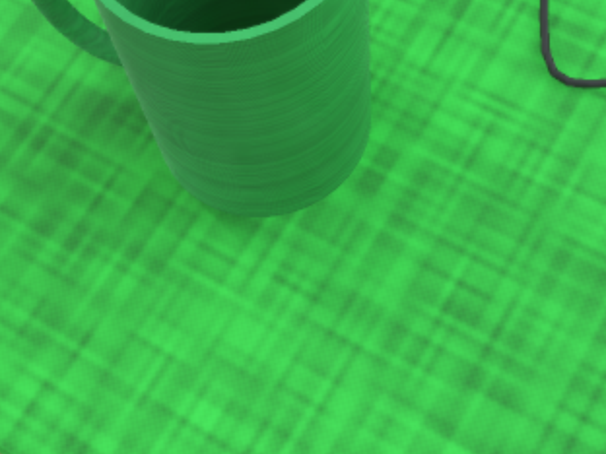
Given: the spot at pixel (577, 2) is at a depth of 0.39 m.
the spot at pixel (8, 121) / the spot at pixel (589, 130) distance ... 0.213 m
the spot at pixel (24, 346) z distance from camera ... 0.353 m
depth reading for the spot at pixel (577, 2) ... 0.39 m
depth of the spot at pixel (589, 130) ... 0.369 m
